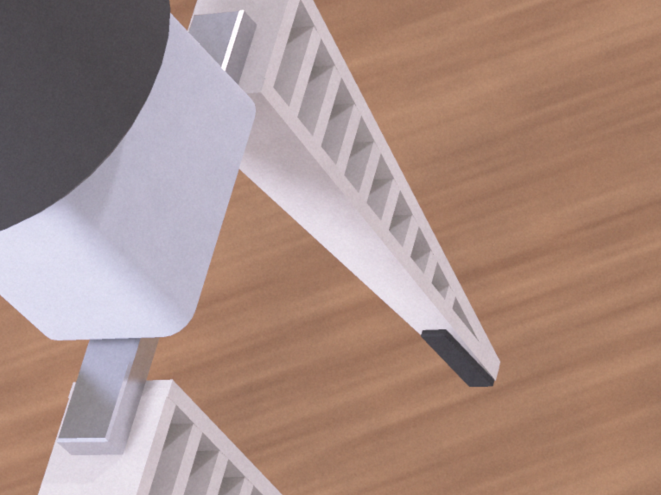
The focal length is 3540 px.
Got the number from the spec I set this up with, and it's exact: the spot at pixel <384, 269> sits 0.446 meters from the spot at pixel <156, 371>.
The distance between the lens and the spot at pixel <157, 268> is 0.868 meters.
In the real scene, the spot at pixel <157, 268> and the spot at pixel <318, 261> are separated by 0.57 meters, point to point.
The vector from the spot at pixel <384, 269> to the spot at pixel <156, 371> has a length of 0.446 meters.
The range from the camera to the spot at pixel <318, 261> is 1.437 meters.
